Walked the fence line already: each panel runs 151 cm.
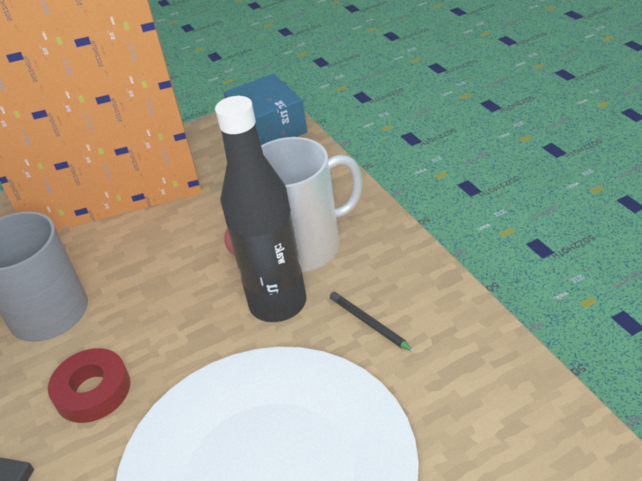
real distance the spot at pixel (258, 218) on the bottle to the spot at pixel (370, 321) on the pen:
15.4 cm
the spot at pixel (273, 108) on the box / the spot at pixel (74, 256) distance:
29.9 cm
